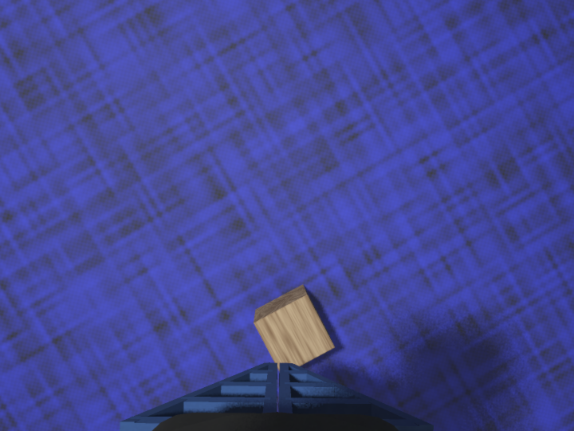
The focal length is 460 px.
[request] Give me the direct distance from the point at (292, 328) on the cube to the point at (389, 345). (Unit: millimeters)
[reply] 67 millimeters
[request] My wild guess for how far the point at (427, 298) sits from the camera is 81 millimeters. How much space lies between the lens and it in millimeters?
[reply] 259 millimeters
